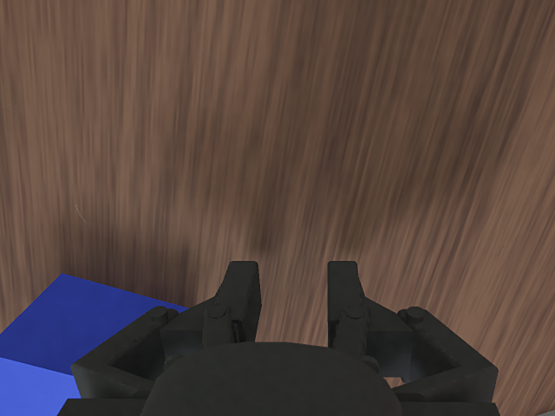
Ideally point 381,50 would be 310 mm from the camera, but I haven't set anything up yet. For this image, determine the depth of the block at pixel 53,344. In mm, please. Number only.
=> 138
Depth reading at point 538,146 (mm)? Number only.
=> 131
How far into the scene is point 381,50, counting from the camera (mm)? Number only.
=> 125
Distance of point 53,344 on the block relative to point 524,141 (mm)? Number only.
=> 156
